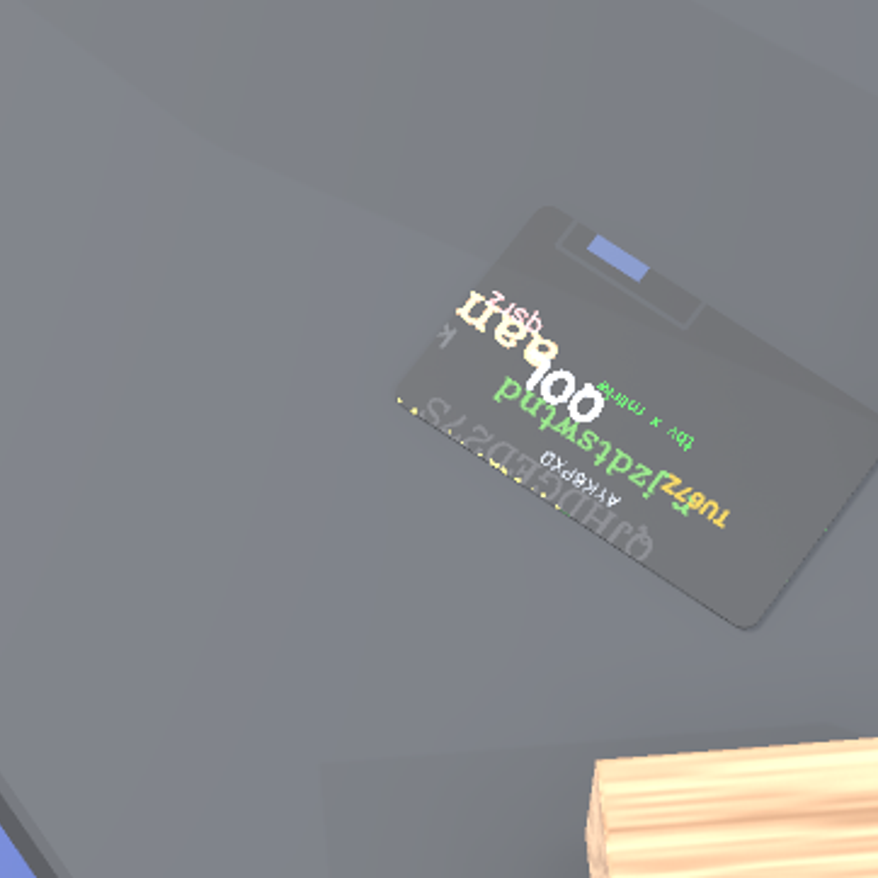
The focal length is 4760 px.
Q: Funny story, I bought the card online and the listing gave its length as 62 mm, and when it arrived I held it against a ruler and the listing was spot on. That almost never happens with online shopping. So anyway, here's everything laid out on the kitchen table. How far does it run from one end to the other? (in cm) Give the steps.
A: Physical span ≈ 6.2 cm (from the question)
Answer: 6.2 cm
